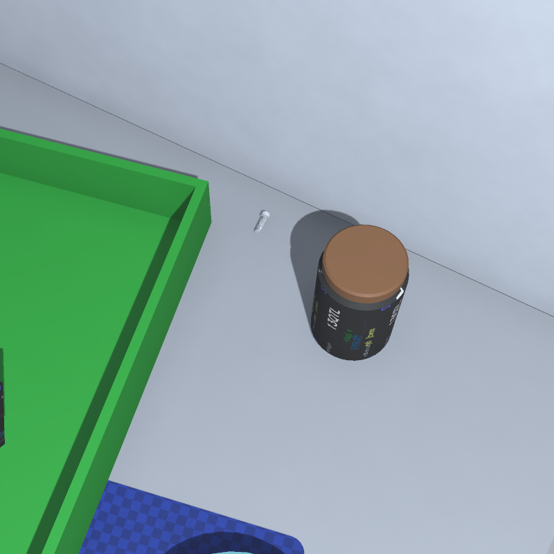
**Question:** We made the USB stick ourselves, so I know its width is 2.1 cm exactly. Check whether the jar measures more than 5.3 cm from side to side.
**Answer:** yes

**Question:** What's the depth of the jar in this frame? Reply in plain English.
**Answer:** Along the camera's viewing axis, the jar is 71.4 cm out.

